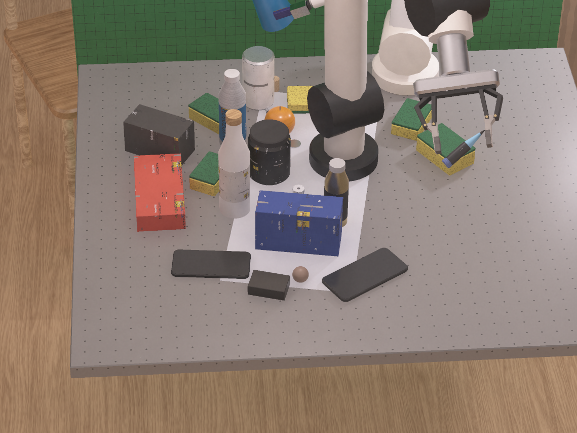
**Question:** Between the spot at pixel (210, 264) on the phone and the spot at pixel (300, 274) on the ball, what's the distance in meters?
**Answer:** The direct distance between the spot at pixel (210, 264) on the phone and the spot at pixel (300, 274) on the ball works out to 0.17 m.

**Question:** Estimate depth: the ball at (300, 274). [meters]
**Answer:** The camera sees the ball at (300, 274) at a depth of 3.32 m.

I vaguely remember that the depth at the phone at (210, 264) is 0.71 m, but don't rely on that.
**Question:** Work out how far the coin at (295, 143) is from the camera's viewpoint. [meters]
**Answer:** The distance from the camera to the coin at (295, 143) is 3.65 m.

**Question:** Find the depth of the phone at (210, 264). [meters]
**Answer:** Along the camera's viewing axis, the phone at (210, 264) is 3.36 m out.

